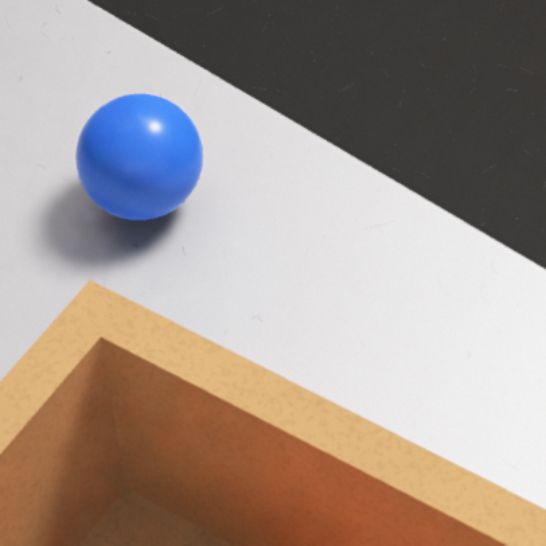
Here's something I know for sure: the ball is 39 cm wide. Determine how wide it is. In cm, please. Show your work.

39 cm can't be right, so I'll go by the picture.
Depth ≈ 63.3 cm
Opposite edges: (75, 157), (202, 157)
Apparent span = 202 - 75 = 127 px
Focal length ≈ 2050 px
True span = depth * apparent span / focal length = 63.3 * 127 / 2050 = 3.9 cm
